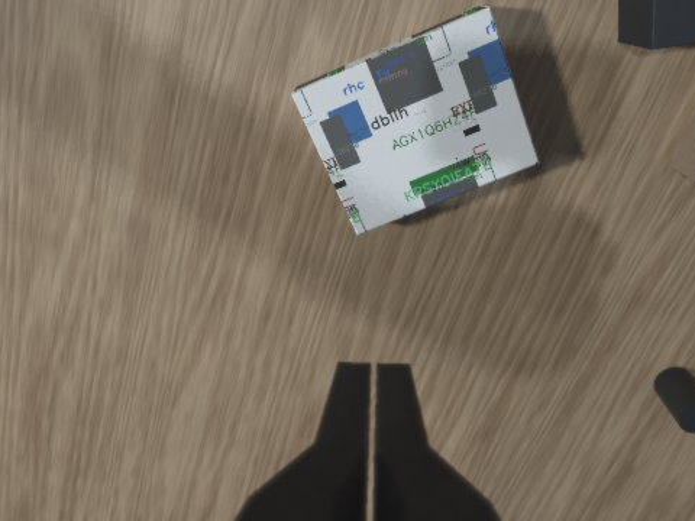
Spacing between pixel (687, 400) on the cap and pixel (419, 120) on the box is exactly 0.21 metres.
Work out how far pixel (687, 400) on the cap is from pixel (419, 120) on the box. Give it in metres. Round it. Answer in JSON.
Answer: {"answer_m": 0.21}
